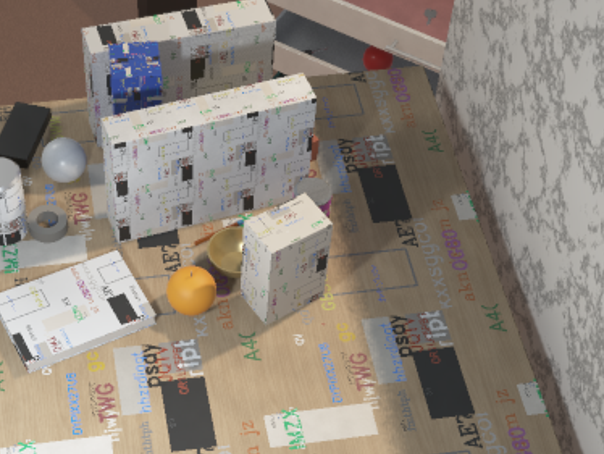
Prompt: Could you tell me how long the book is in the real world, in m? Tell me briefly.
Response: It comes to about 0.19 metres.

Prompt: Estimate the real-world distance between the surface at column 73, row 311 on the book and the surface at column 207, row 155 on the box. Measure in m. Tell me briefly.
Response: 0.28 metres

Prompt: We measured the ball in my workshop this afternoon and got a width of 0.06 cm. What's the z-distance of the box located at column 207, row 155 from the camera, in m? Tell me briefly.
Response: 1.88 metres, roughly.

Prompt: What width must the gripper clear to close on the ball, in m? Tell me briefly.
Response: 0.06 cm can't be right. It looks like about 0.06 metres.

